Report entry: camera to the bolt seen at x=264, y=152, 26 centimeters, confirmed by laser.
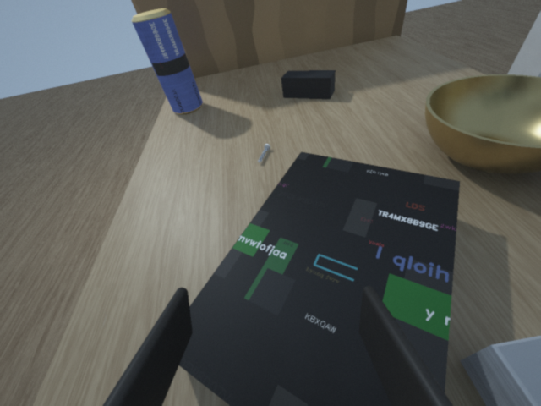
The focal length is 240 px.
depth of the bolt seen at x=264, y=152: 26 centimeters
